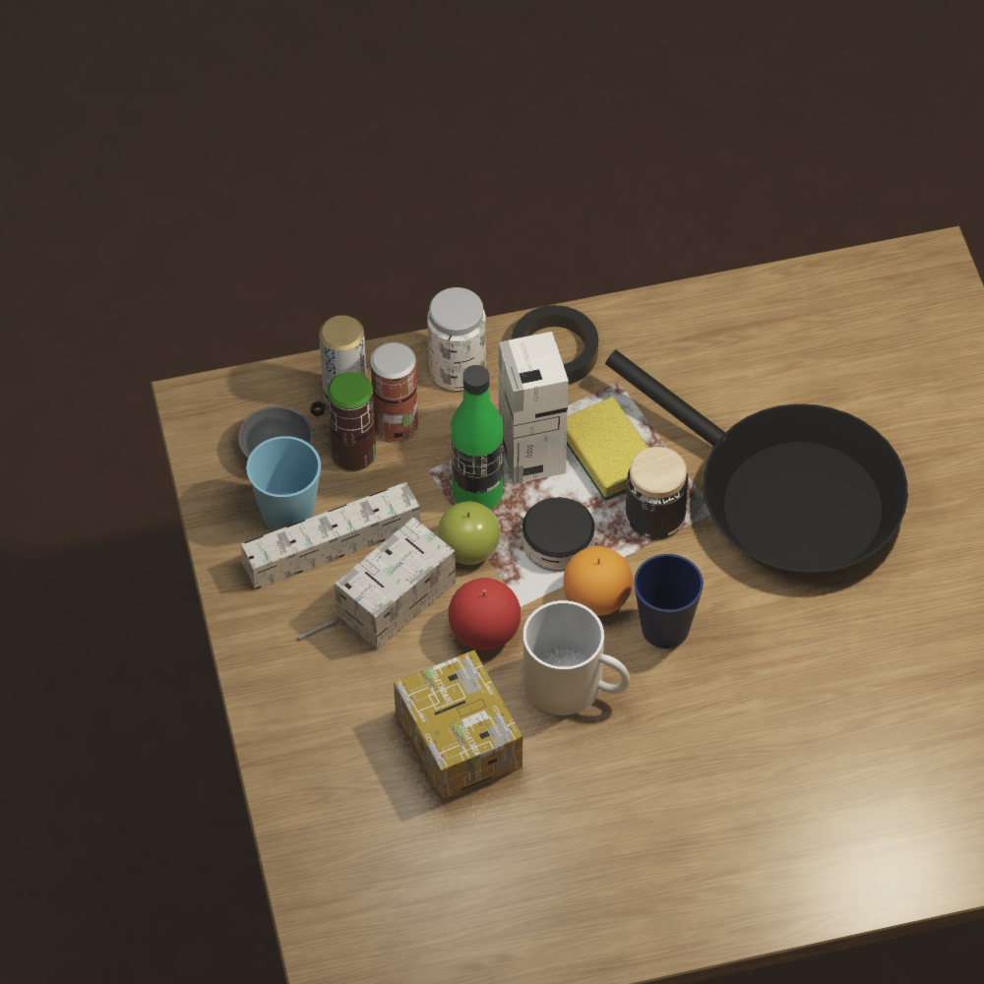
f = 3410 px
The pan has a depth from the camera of 13.3 feet.
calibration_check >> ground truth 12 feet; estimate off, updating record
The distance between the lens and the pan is 12 feet.
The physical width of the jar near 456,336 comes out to 0.2 feet.
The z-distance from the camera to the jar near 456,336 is 12 feet.
